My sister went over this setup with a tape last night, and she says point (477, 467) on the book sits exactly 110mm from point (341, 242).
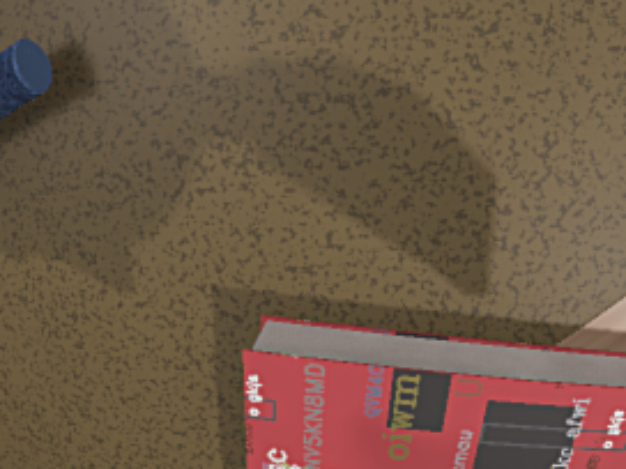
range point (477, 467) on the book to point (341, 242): 110mm
